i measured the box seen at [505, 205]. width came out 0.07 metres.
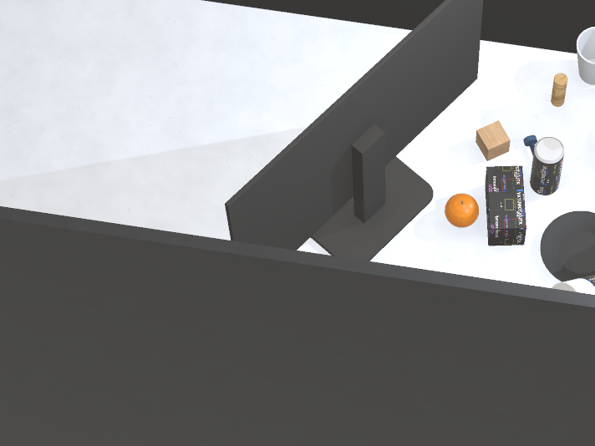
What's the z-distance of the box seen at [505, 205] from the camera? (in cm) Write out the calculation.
Physical span: about 7.0 cm (as stated)
Edges: (487, 206), (524, 204)
Span in pixels = sqrt((524 - 487)^2 + (206 - 204)^2) = 37 px
Focal length: about 2070 px
Depth = focal length * physical span / span in pixels = 2070 * 7.0 / 37 = 391.6 cm
